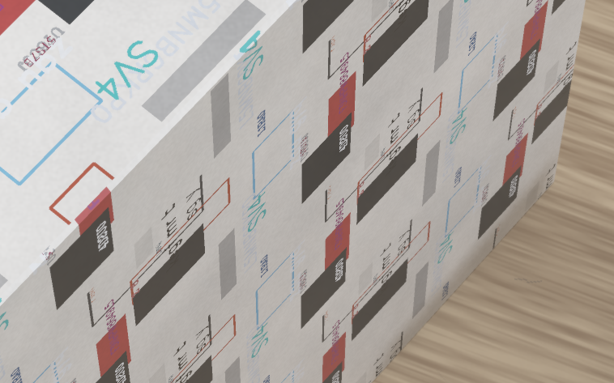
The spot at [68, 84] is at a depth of 49.8 centimetres.
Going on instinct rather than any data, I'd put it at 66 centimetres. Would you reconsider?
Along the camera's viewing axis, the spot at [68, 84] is 49.8 centimetres out.
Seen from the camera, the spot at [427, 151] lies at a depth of 62.4 centimetres.
